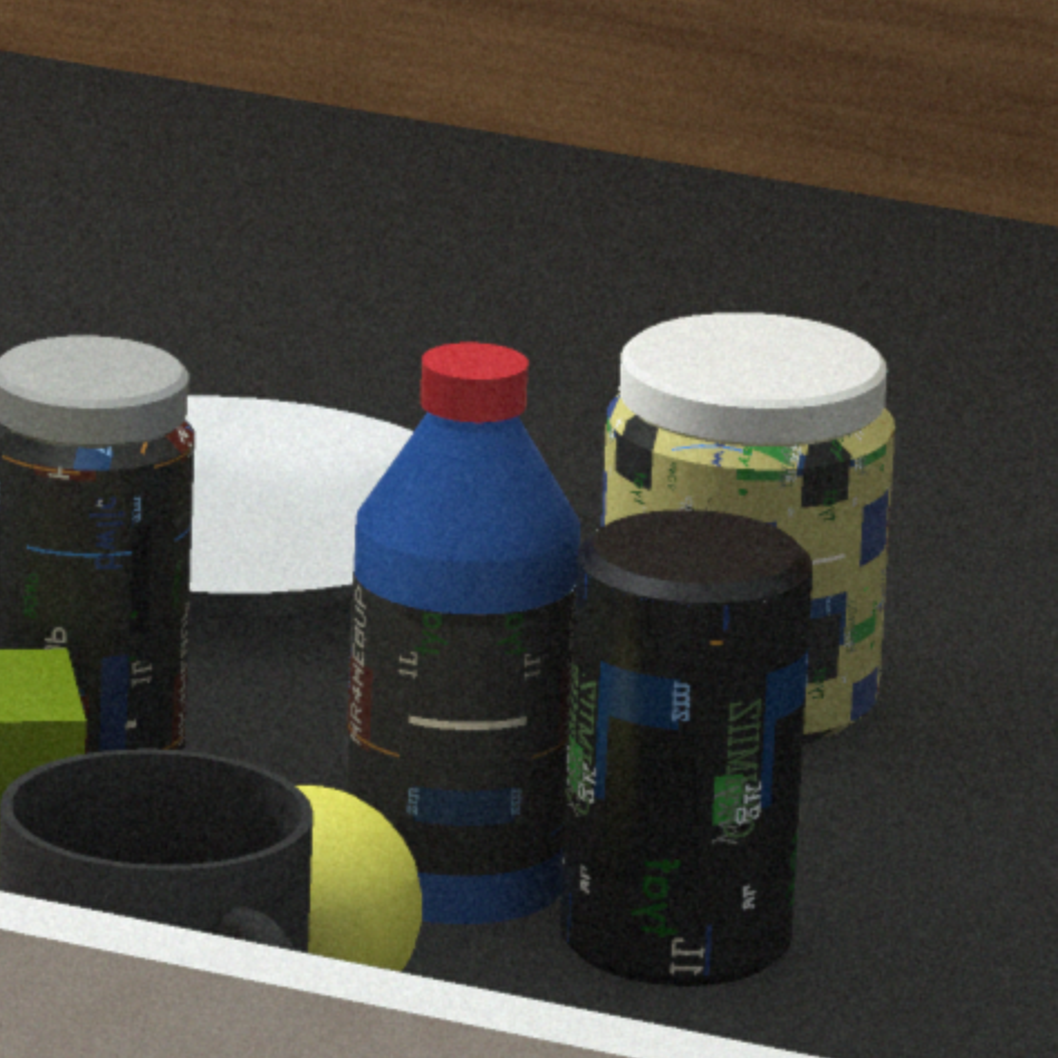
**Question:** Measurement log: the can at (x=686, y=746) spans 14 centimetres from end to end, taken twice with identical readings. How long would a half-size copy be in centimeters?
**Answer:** 7

